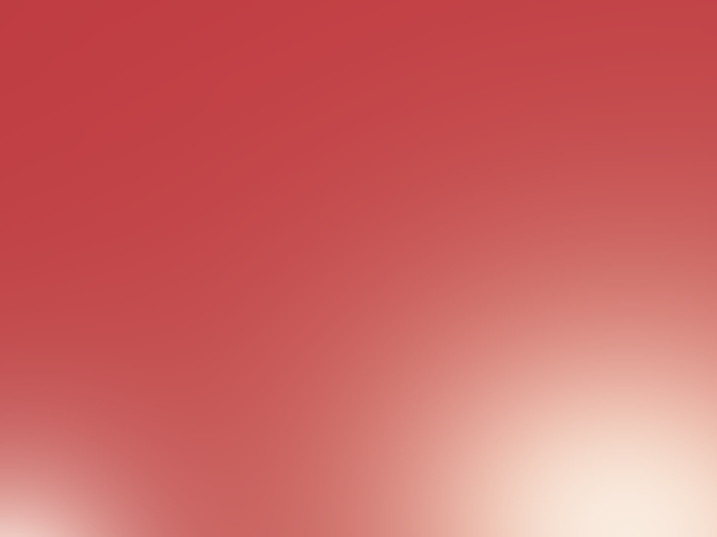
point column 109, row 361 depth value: 17.5 cm.
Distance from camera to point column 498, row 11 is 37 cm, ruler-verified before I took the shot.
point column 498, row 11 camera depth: 37 cm.
